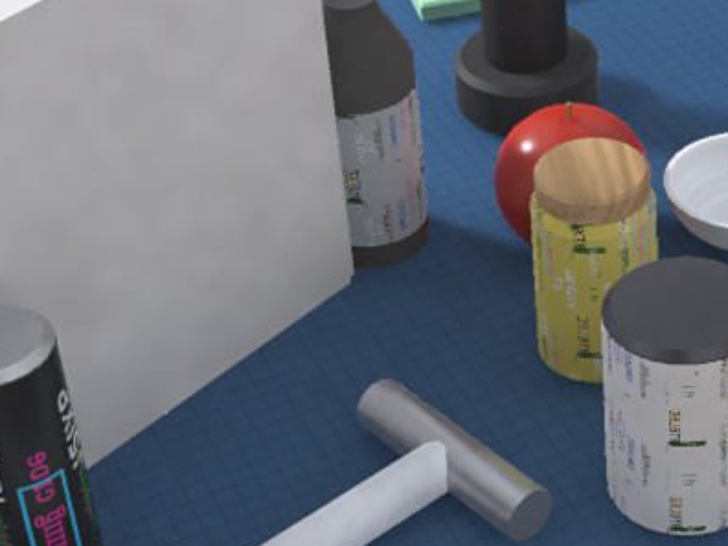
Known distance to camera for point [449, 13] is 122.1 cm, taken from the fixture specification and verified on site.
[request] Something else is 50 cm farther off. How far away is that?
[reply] That would be 172.1 cm.
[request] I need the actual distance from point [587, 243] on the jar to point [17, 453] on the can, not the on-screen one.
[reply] It comes to 25.1 cm.
